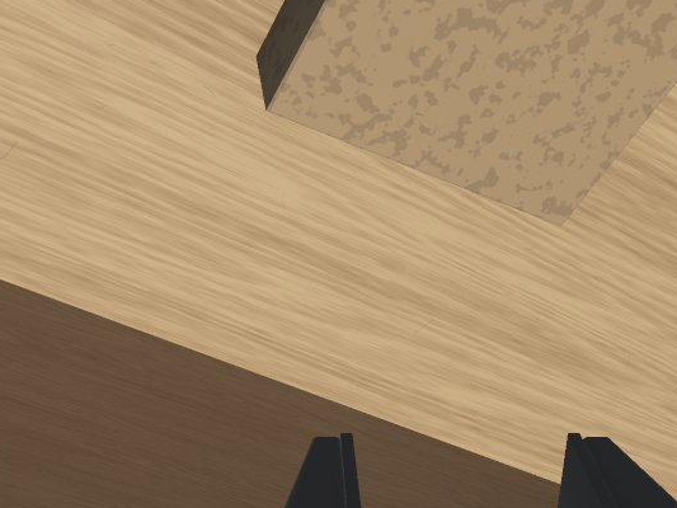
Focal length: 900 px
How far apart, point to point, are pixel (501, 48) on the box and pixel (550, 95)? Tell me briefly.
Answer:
That's roughly 21 mm.
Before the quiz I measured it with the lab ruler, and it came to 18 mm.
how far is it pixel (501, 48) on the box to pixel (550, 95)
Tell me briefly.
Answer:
Straight line: 18 mm.
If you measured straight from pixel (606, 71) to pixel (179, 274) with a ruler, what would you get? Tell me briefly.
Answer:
128 mm
